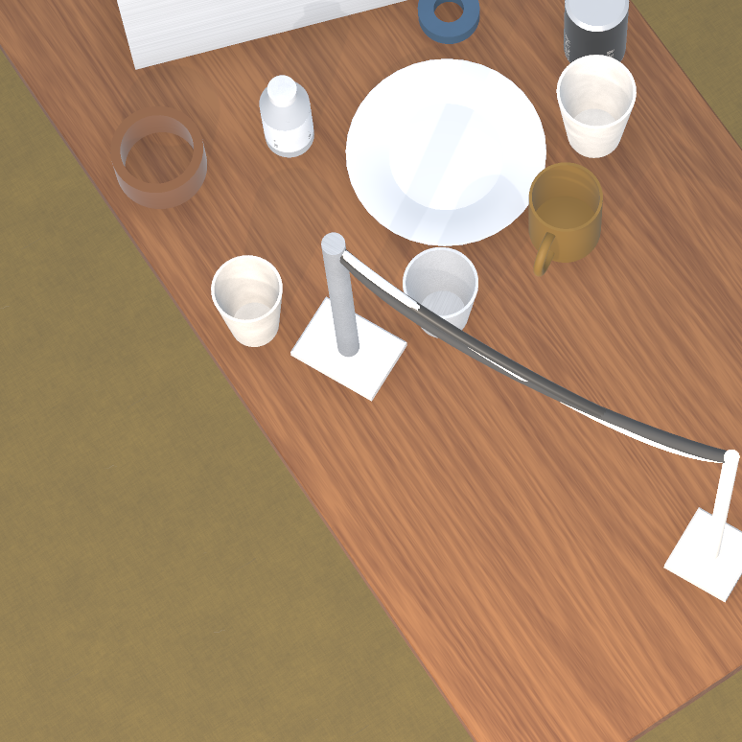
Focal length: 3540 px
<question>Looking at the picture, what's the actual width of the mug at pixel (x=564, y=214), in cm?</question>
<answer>~7 centimeters</answer>
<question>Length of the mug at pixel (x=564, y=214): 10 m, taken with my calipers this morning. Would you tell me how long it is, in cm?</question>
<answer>That 10 m doesn't fit this picture. I'd estimate 10 centimeters.</answer>
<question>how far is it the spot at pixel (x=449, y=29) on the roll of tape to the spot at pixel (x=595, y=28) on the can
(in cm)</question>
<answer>~19 centimeters</answer>
